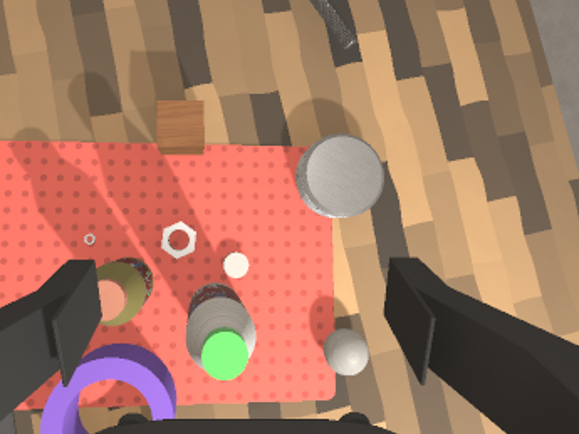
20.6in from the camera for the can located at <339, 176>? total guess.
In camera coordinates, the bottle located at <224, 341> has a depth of 10.8in.
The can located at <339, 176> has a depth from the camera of 16.8in.
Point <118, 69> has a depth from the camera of 16.4in.
